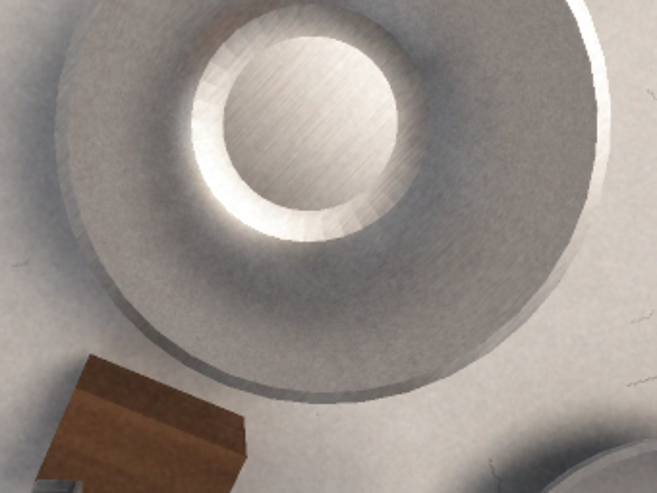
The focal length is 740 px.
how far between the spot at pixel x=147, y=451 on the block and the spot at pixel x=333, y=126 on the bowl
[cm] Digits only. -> 10
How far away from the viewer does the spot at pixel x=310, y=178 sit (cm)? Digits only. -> 21
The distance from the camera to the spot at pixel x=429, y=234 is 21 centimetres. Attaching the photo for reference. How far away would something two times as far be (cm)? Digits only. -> 42
